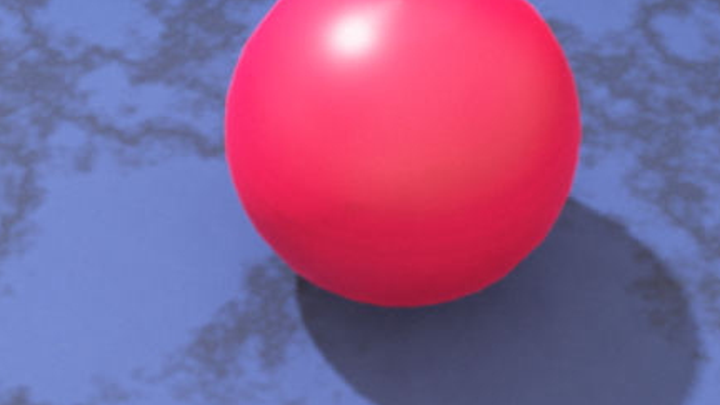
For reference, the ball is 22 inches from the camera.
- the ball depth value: 22 inches
